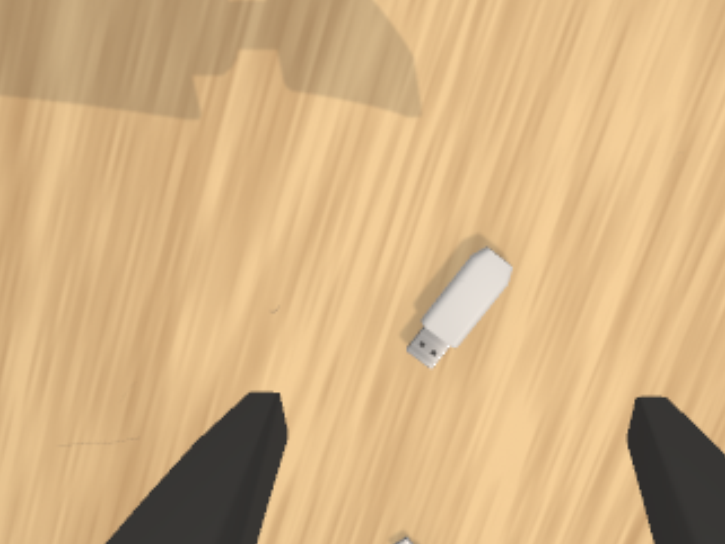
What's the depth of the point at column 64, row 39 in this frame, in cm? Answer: 23.1 cm, roughly.
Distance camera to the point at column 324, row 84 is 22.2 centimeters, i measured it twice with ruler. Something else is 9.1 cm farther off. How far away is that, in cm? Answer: It works out to 31.3 cm.
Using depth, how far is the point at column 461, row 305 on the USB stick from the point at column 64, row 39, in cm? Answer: It comes to 16.3 cm.
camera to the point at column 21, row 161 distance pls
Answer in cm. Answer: The depth is 24 cm.
